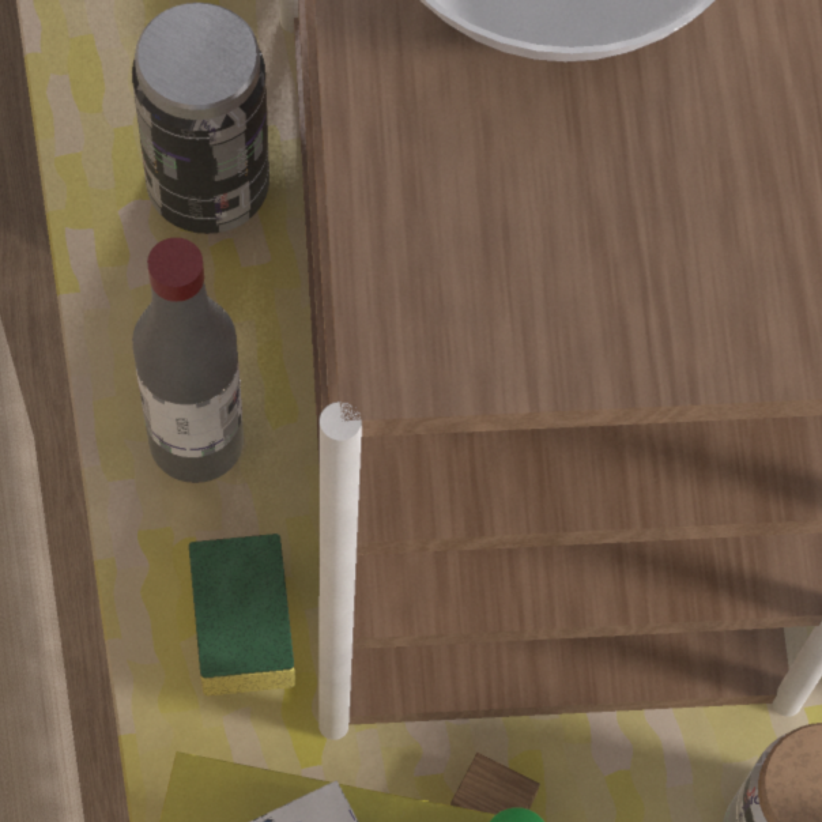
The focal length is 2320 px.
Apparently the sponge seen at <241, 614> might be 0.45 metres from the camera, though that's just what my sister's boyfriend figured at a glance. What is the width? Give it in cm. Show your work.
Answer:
Distance from the camera ≈ 137.9 cm
Edge pixels: (194, 619), (288, 610)
Size in pixels = √((288 - 194)² + (619 - 610)²) = 94 px
Actual size = distance from the camera × size in pixels / focal length = 137.9 × 94 / 2320 = 5.6 cm
